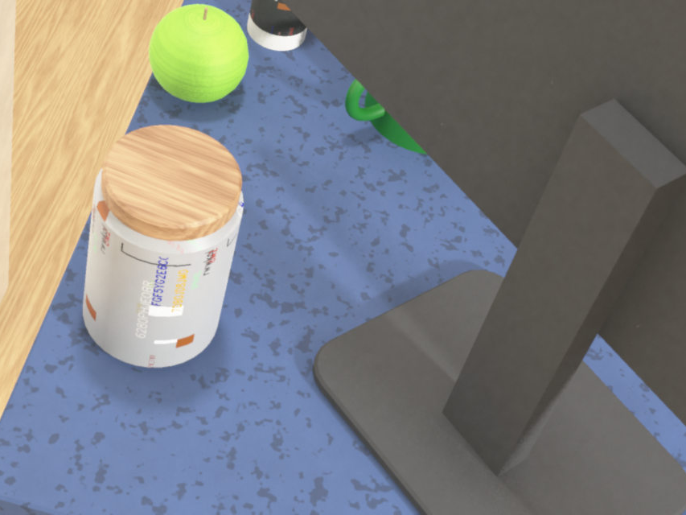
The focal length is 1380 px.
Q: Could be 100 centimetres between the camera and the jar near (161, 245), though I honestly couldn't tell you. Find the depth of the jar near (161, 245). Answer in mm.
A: 781
